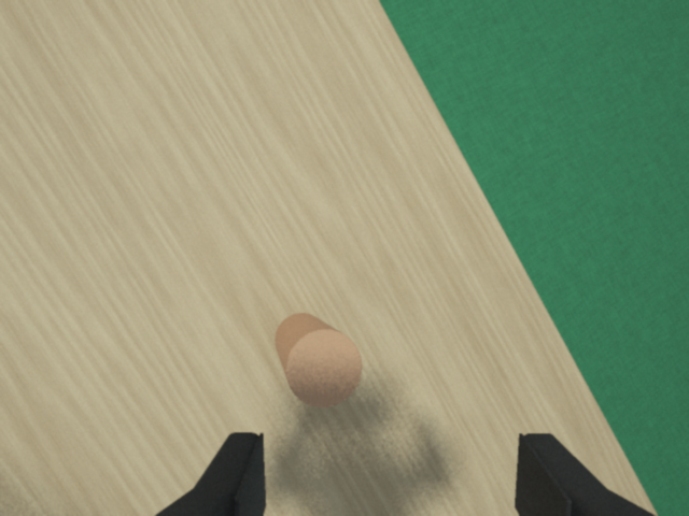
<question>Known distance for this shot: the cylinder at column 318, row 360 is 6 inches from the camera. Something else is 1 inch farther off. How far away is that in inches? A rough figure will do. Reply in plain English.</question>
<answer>It works out to 7 inches.</answer>
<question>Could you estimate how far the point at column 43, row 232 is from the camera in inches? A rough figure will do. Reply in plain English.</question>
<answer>The camera is 8 inches from the point at column 43, row 232.</answer>
